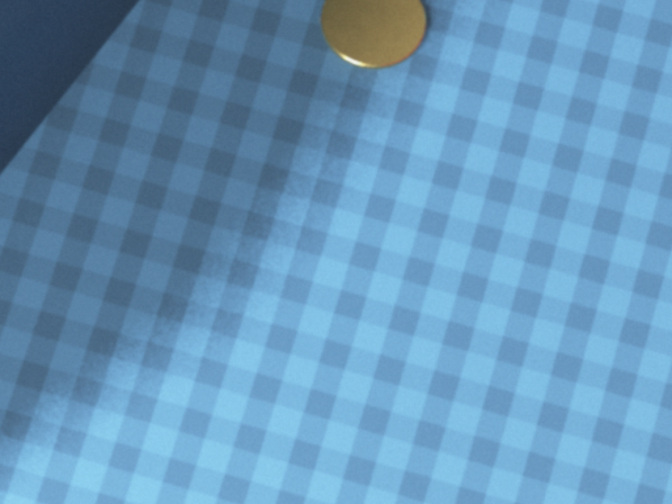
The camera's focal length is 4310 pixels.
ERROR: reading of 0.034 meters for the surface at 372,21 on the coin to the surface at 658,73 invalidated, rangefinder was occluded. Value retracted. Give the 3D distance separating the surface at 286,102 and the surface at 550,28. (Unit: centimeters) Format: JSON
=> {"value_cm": 6.6}
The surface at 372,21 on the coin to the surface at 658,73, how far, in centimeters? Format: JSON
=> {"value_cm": 6.8}
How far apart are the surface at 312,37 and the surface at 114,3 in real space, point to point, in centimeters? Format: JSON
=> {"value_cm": 4.9}
